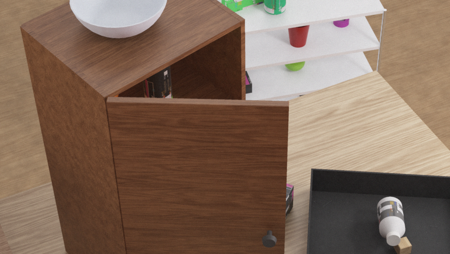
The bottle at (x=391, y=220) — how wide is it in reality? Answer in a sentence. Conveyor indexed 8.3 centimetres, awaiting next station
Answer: I'd say 6 centimetres.
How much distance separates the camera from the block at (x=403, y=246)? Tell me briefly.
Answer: About 221 centimetres from the camera.
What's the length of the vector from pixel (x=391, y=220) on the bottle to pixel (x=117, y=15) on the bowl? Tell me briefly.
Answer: Roughly 78 centimetres in a straight line.
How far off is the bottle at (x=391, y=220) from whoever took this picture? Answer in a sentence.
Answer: That's 220 centimetres.
